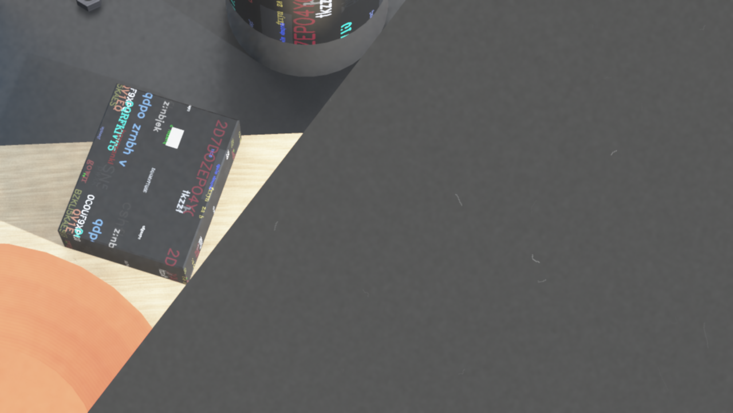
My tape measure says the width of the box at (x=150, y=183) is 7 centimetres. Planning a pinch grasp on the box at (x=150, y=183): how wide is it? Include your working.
Real size ~ 7.0 cm (given)
There's nothing to calculate: the width is 7.0 cm.
